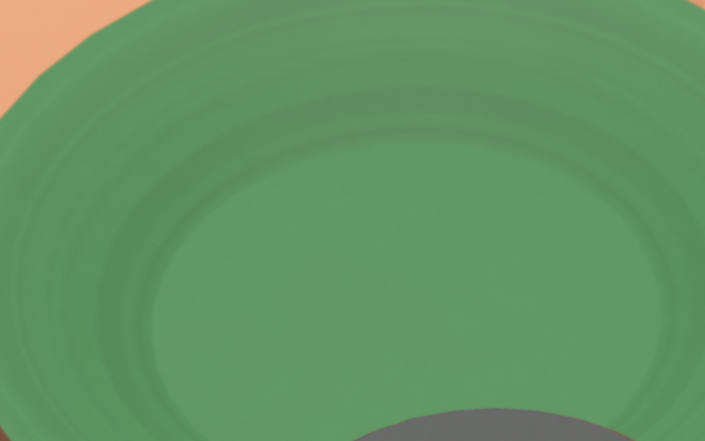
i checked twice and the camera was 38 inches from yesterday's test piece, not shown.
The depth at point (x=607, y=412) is 37 inches.
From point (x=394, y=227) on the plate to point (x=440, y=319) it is 0.9 inches.
